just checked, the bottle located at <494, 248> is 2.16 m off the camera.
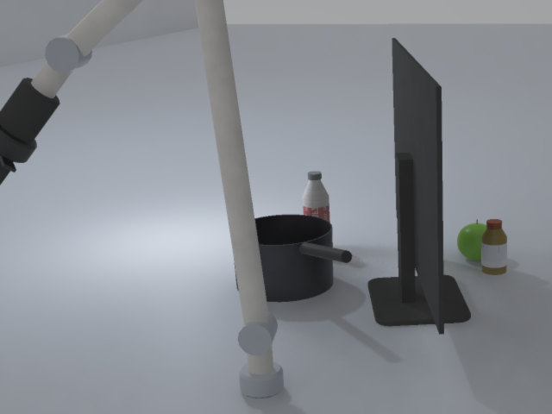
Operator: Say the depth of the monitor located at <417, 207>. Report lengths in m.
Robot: ~1.91 m.
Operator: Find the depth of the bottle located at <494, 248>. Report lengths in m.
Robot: 2.16 m.
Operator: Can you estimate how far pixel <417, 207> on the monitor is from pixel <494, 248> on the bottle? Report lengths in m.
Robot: ~0.34 m.
